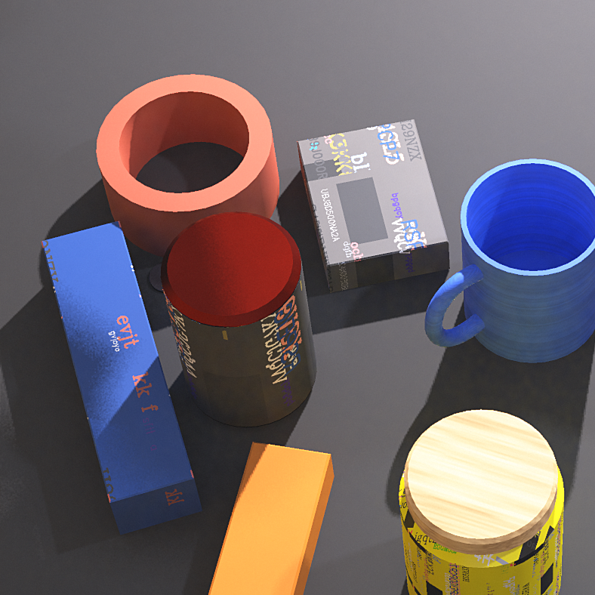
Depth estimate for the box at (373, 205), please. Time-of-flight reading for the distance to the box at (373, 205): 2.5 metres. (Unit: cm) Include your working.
Depth ≈ 250.0 cm, as given
So the depth is 250.0 cm.
